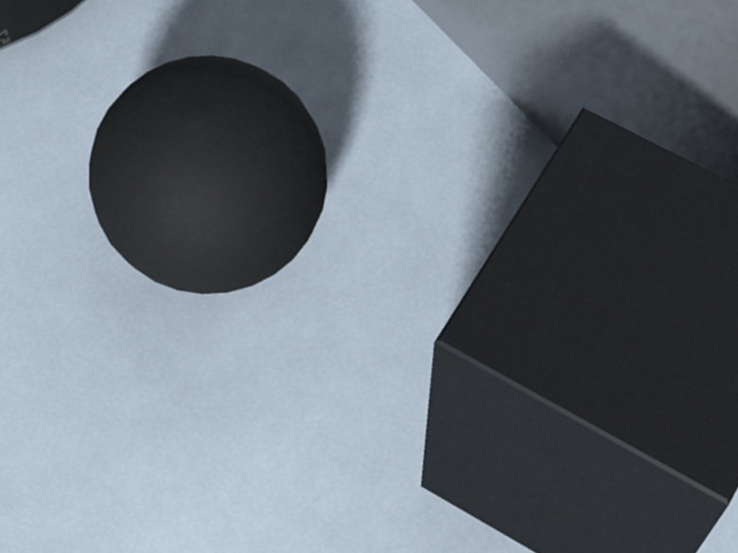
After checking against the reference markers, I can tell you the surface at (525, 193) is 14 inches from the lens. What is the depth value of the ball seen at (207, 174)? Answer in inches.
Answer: The depth is 12.1 inches.
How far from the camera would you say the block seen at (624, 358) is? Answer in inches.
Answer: 10.1 inches from the camera.
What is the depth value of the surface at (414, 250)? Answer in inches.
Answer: 13.8 inches from the camera.
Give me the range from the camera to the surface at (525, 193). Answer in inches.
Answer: Using the given value, 14 inches.
